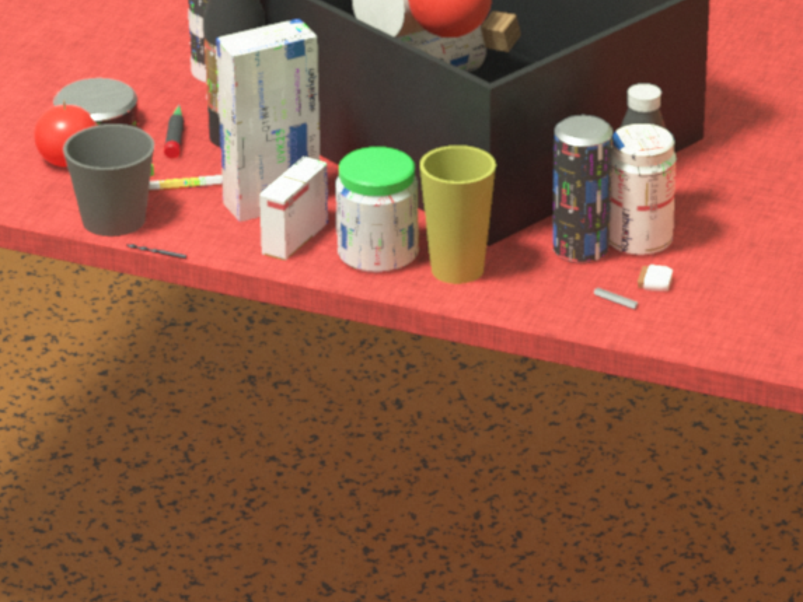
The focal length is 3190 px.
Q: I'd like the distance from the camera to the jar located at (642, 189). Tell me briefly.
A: About 296 centimeters from the camera.
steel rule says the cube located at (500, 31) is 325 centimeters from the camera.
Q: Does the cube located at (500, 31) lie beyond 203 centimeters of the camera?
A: Yes
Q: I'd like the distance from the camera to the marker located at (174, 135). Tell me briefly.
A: 318 centimeters from the camera.
